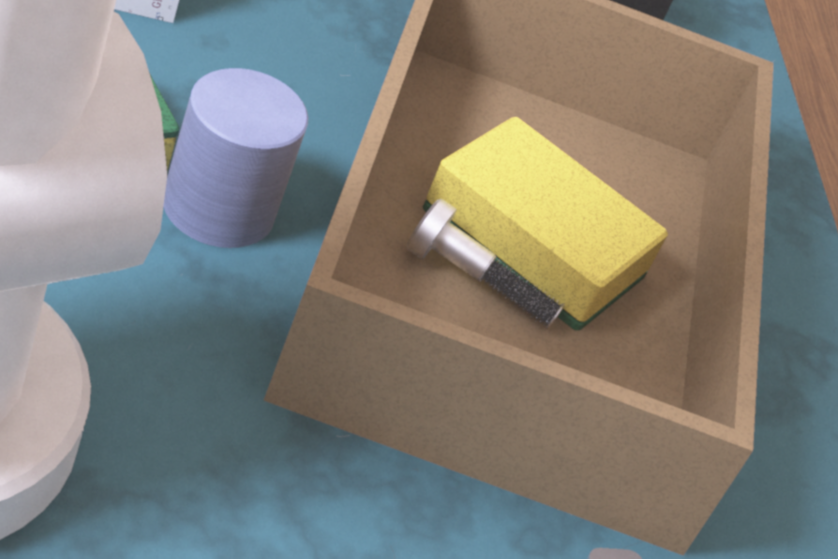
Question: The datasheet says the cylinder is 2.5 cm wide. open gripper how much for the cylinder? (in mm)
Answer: 25

